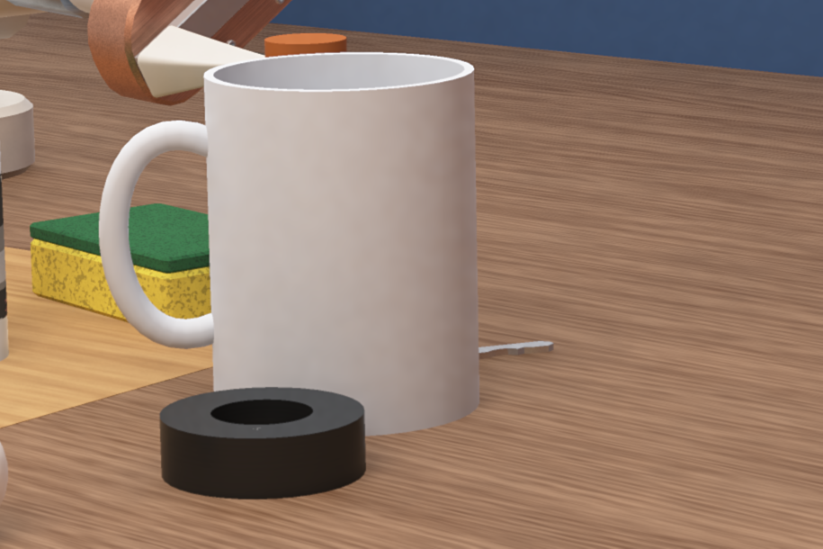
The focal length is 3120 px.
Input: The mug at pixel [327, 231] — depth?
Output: 39.3 inches
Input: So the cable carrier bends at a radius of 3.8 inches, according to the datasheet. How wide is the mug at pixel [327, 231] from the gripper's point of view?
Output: 4.9 inches
